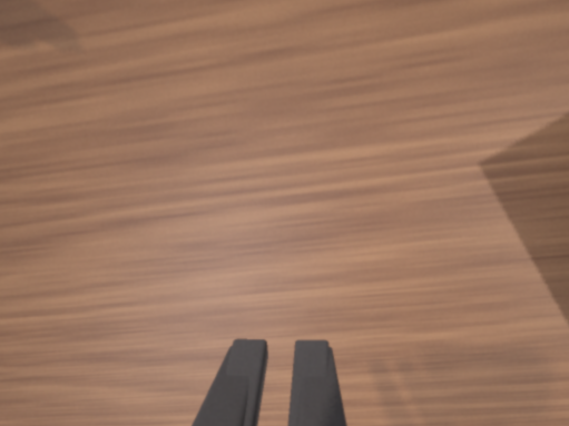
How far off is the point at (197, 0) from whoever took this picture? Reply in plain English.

The scene depth at the point at (197, 0) is 14.2 centimeters.

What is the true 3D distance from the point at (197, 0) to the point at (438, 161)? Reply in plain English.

The Euclidean distance from the point at (197, 0) to the point at (438, 161) measures 10.9 centimeters.

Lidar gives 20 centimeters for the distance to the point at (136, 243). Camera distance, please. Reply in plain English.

The point at (136, 243) sits 20 centimeters from the camera.

